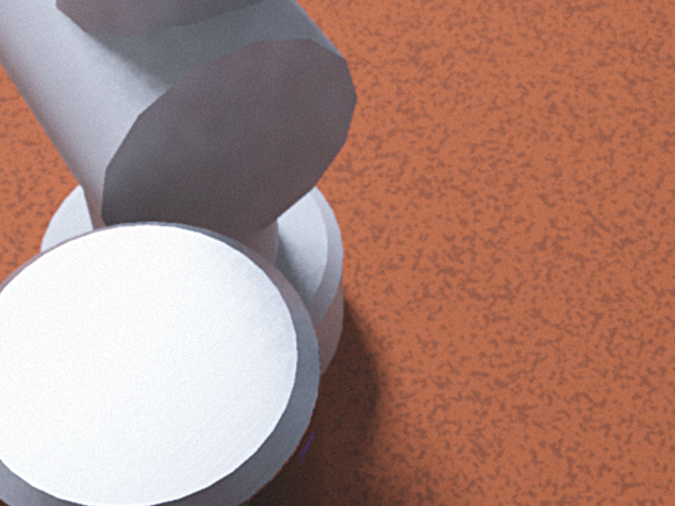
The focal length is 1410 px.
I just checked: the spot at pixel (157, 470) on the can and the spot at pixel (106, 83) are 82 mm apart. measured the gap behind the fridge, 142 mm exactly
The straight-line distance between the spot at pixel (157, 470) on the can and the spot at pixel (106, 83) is 82 mm.
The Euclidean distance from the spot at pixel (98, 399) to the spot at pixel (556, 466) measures 164 mm.
